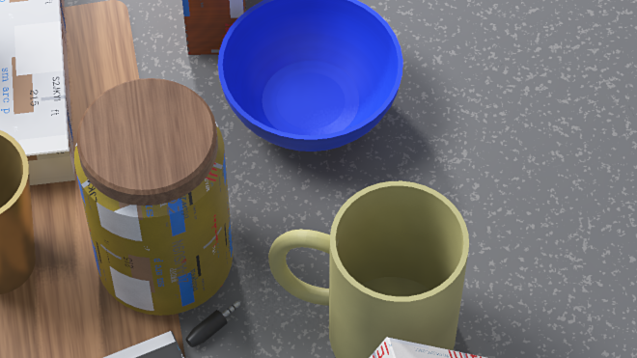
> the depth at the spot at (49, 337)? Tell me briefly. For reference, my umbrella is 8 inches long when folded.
About 39.8 inches from the camera.
